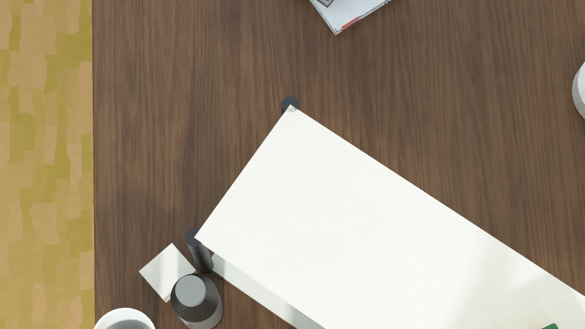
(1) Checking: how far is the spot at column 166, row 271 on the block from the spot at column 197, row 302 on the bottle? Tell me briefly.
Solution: Close to 14.3 cm.
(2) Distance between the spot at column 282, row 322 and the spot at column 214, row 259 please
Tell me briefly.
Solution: It comes to 10.5 cm.
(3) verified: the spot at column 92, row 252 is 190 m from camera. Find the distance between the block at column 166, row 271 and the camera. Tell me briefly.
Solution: That's 120.4 cm.
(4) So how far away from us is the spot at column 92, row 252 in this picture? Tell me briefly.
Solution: About 189.8 cm, going by the photo. Is 190 m a typo?
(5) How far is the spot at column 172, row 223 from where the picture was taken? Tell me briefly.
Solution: Roughly 125 cm from the viewpoint.
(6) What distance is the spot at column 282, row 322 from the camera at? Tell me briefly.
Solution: Looks like 122.1 cm.
